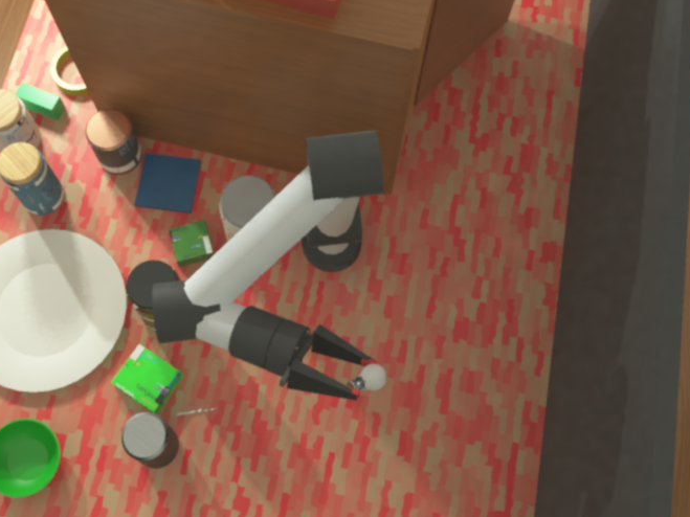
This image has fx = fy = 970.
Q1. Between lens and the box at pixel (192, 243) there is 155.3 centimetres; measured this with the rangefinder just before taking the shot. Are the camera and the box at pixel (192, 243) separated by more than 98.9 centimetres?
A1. yes

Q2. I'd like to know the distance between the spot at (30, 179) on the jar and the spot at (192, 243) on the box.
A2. about 27 centimetres

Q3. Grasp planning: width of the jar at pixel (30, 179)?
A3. about 6.6 centimetres

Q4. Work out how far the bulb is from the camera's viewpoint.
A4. about 113.2 centimetres

